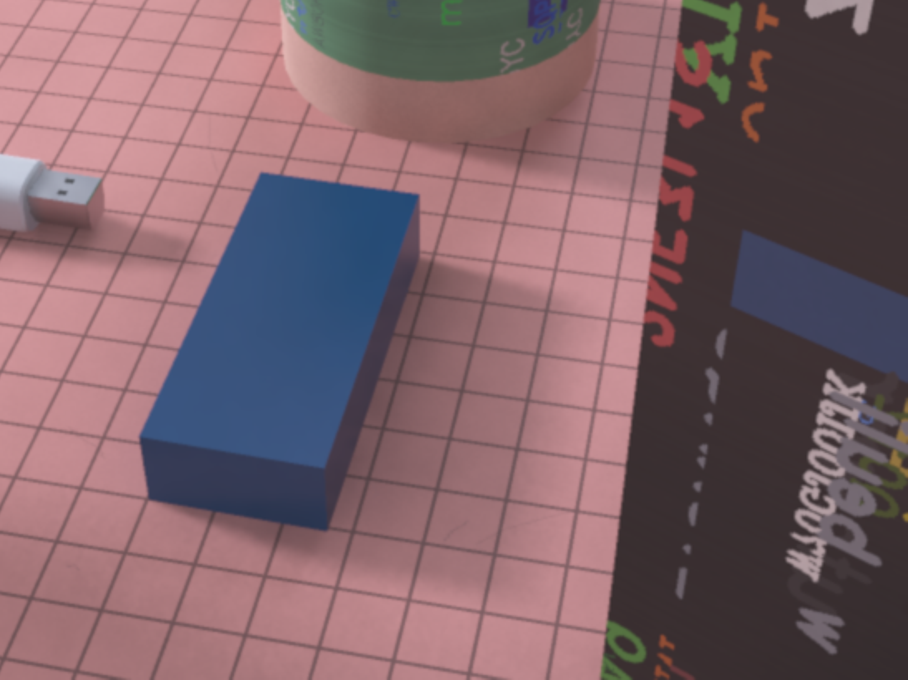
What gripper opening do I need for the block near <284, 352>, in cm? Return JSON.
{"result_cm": 3.2}

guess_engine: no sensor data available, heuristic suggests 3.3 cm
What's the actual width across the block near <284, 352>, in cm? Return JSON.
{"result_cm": 3.2}

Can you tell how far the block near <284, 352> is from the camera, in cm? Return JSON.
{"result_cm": 28.3}

